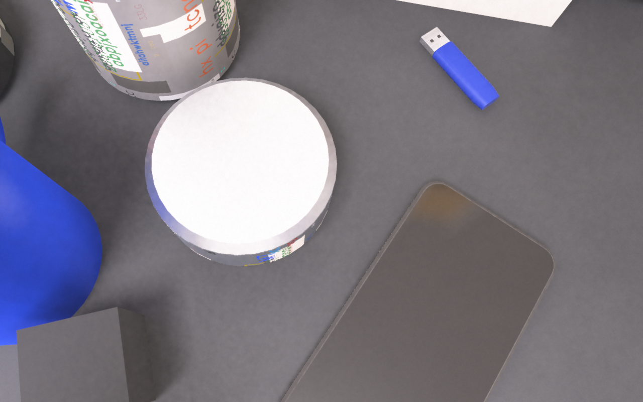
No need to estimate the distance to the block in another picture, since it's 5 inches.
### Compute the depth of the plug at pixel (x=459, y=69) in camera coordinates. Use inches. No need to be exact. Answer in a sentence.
The range from the camera to the plug at pixel (x=459, y=69) is 11 inches.

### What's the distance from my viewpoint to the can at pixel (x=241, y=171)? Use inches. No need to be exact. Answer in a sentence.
The z-distance from the camera to the can at pixel (x=241, y=171) is 9 inches.

